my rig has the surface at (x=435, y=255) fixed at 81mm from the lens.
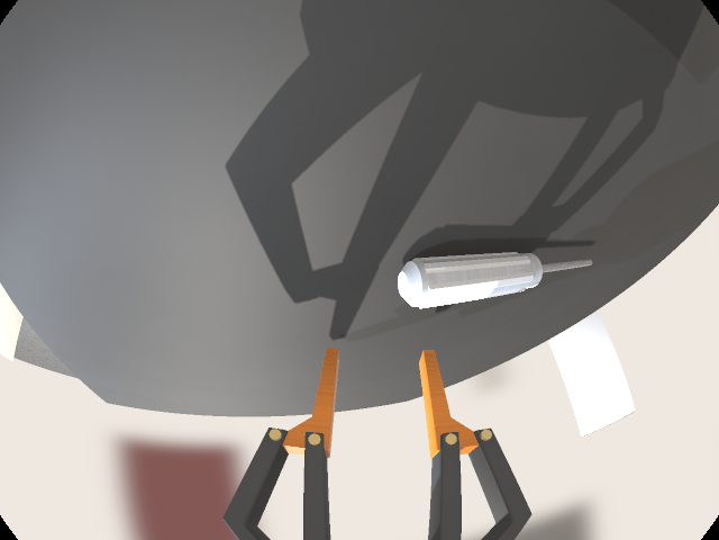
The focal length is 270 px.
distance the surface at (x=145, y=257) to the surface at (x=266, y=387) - 164mm
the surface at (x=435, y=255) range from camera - 81mm
